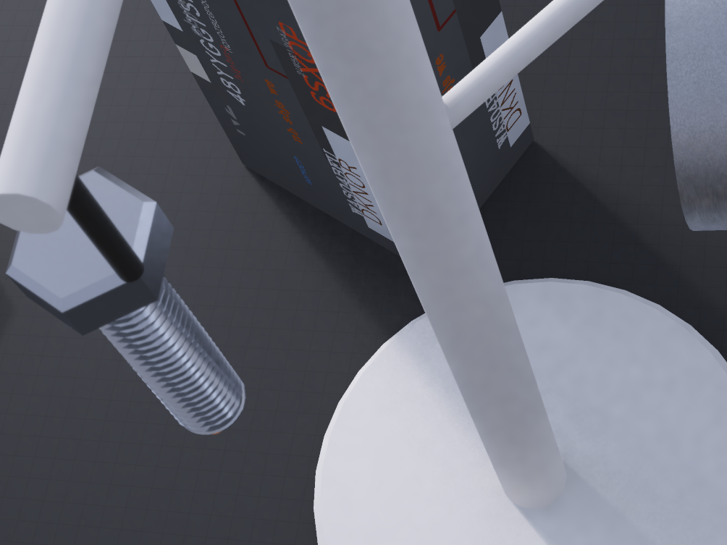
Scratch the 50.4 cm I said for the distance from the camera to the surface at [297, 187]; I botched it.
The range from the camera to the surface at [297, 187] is 59.3 cm.
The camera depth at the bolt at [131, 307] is 20.3 cm.
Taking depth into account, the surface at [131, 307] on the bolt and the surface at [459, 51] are 32.5 cm apart.
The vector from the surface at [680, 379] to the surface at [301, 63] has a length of 16.2 cm.
